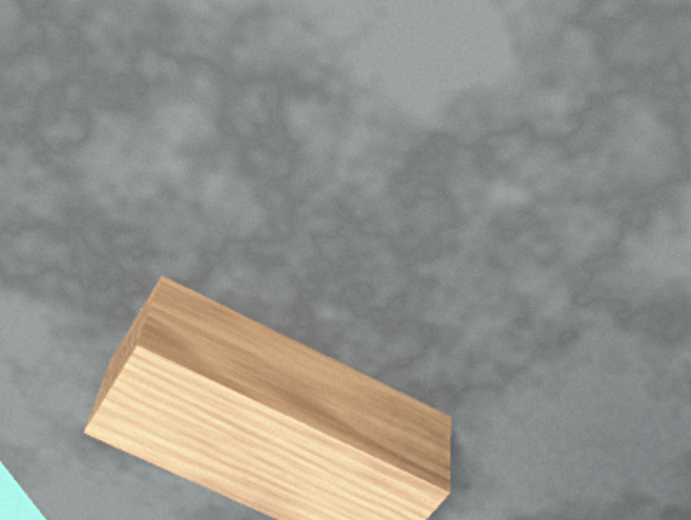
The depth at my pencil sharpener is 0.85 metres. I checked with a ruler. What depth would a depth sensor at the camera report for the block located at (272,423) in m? Roughly 0.26m.
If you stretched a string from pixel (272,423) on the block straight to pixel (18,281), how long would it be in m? Somewhere around 0.068m.
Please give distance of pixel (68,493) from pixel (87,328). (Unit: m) That's roughly 0.056m.
